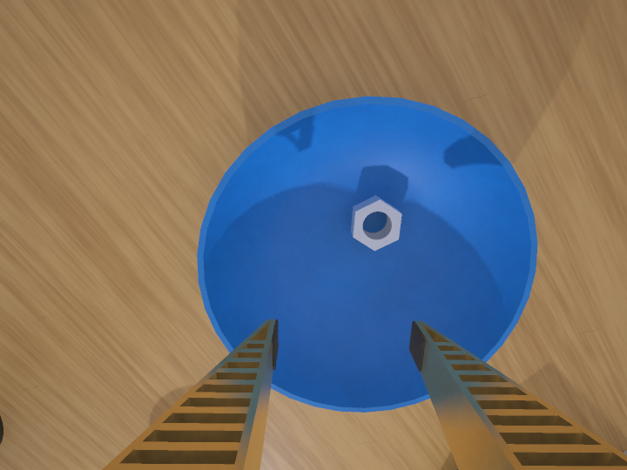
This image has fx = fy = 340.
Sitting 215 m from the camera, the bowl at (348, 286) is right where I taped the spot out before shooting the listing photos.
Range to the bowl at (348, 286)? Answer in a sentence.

215 m can't be right. It looks like about 215 millimetres.

